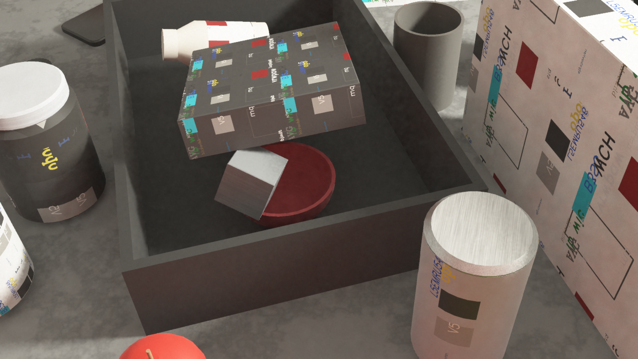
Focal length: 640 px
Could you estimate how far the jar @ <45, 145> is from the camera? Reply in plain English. That's 0.496 metres.
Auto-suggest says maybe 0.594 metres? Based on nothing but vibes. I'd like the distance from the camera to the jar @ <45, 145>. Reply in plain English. I'd say 0.496 metres.
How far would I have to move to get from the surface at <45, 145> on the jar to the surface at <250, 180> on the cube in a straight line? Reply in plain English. That's roughly 0.165 metres.
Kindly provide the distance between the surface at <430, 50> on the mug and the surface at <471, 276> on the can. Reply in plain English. Around 0.296 metres.
